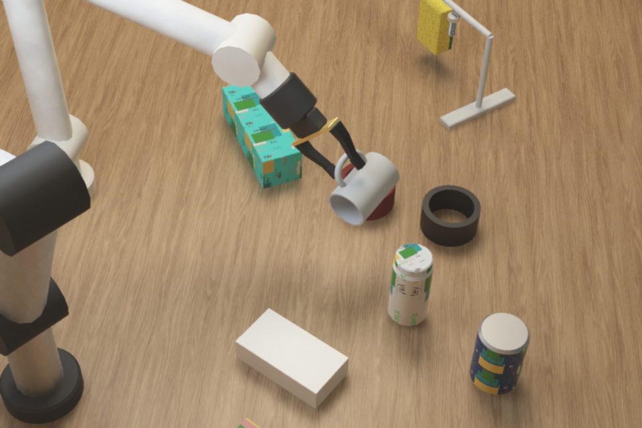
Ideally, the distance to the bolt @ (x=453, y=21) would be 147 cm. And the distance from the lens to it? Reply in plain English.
The bolt @ (x=453, y=21) sits 193 cm from the camera.
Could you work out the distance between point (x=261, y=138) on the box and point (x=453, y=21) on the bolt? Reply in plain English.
From point (x=261, y=138) on the box to point (x=453, y=21) on the bolt it is 42 cm.
